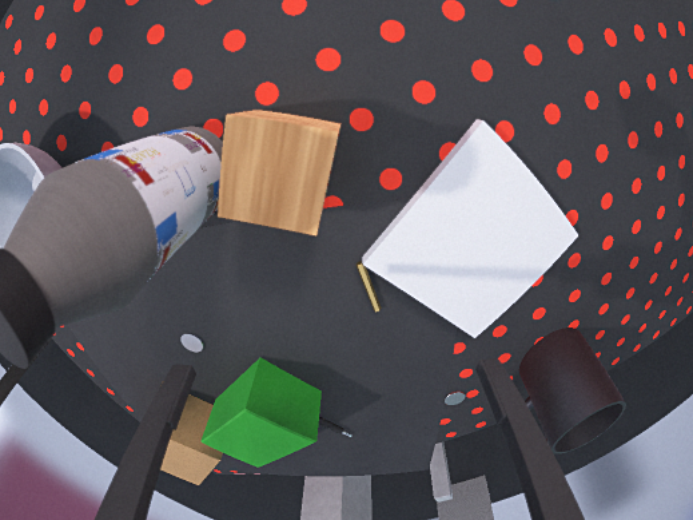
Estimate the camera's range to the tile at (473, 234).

16.2 cm

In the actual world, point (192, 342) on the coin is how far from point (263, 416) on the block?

8.3 cm

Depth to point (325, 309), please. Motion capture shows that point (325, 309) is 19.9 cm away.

19.9 cm

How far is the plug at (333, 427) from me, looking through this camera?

26.3 cm

